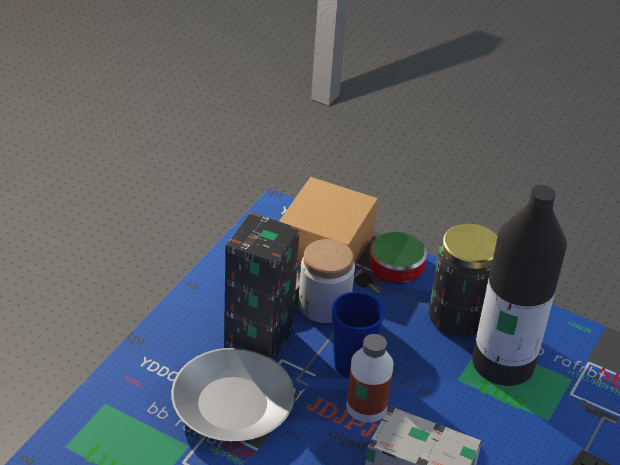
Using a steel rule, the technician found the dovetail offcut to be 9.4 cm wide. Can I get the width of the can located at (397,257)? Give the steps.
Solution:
Distance ≈ 190.1 cm
Endpoints: (369, 257), (426, 257)
Span in the image = 426 − 369 = 57 px
Focal length ≈ 1280 px
Actual span = distance × span in the image / focal length = 190.1 × 57 / 1280 = 8.5 cm
